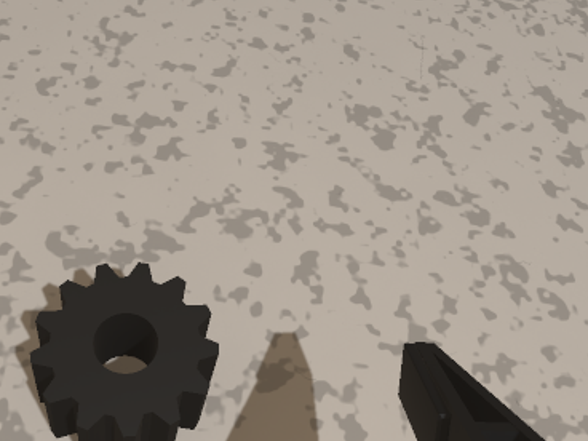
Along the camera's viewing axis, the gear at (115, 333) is 15.9 cm out.
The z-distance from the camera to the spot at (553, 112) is 24.9 cm.
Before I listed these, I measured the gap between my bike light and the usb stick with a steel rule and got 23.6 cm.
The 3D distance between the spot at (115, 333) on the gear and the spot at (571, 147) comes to 15.9 cm.
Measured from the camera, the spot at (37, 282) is 17.6 cm away.
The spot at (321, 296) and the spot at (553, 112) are 11.1 cm apart.
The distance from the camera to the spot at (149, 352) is 16.3 cm.
